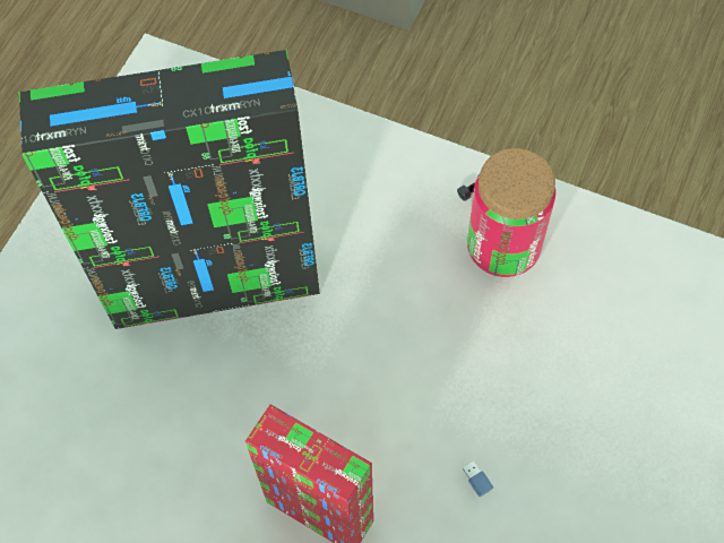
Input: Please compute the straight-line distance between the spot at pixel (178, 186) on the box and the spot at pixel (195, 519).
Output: 0.312m
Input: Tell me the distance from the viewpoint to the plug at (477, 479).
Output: 0.996m
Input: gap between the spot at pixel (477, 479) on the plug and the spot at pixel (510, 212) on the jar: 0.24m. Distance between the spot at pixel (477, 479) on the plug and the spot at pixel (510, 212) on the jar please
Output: 0.24m
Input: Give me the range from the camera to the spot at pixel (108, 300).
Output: 1.022m
